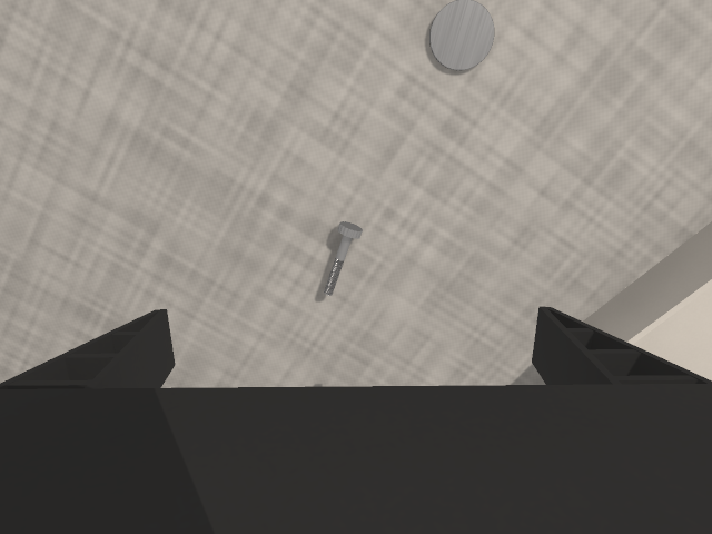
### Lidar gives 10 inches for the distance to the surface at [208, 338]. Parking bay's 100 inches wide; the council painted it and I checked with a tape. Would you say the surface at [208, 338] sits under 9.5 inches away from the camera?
no

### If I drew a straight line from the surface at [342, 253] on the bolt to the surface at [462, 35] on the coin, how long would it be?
4.2 inches

